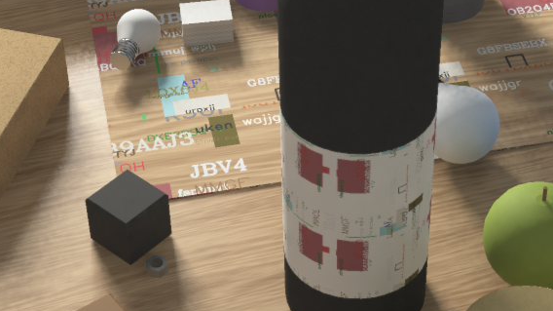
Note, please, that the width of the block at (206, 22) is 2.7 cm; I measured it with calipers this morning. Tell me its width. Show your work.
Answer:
True size ≈ 2.7 cm (your figure)
So the width is 2.7 cm.
